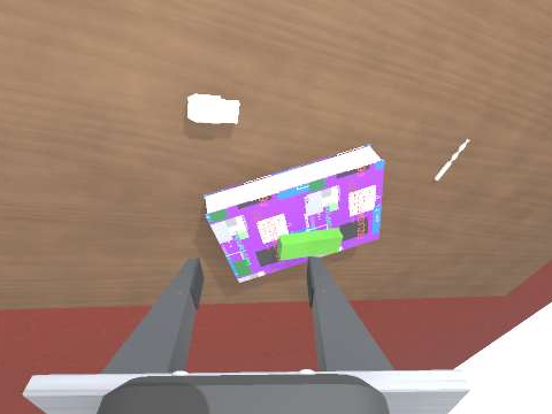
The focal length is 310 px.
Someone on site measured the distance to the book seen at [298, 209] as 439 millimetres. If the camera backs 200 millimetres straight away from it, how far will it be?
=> 639 millimetres
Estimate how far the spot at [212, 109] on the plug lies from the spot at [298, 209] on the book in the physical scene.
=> 179 millimetres
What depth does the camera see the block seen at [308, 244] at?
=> 465 millimetres
